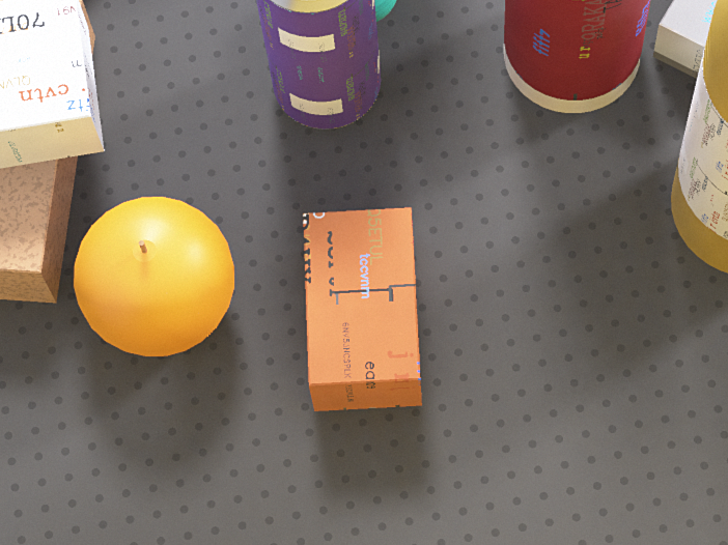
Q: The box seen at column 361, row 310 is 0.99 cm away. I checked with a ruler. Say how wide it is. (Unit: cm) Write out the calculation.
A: 0.99 cm can't be right, so I'll go by the picture.
Distance from the camera ≈ 99.4 cm
Edge pixels: (306, 312), (416, 306)
Size in pixels = √((416 - 306)² + (312 - 306)²) = 110 px
Focal length ≈ 2200 px
Real size = distance from the camera · size in pixels / focal length = 99.4 · 110 / 2200 = 5.0 cm
